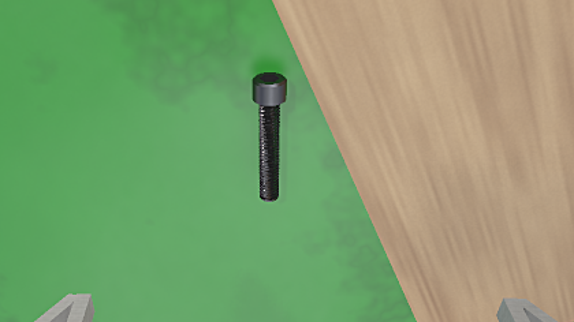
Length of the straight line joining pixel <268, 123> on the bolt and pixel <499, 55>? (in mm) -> The distance is about 63 millimeters.
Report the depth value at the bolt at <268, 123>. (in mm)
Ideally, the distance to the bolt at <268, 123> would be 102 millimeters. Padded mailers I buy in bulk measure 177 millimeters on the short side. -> About 153 millimeters.
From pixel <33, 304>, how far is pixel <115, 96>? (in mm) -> The distance is about 95 millimeters.
